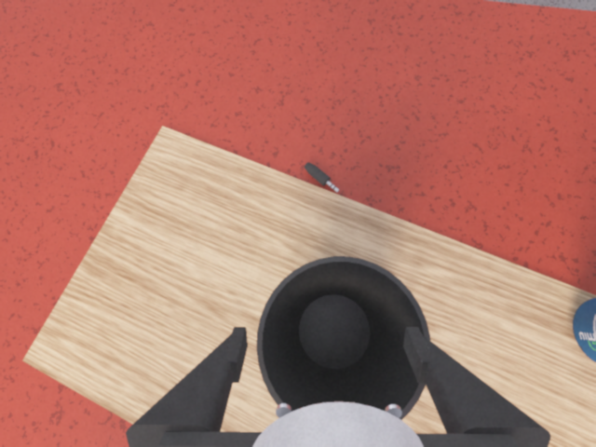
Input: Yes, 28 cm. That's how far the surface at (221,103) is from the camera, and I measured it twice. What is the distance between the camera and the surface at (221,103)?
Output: 28 cm
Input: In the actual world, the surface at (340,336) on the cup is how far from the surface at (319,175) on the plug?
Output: 11.7 cm
